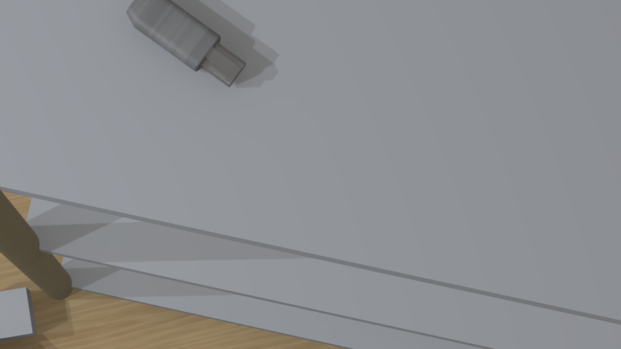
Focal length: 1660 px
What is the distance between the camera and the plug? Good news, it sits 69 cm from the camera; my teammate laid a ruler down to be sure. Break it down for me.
Depth: about 69.0 cm (as stated)
There's nothing to calculate: the depth is 69.0 cm.
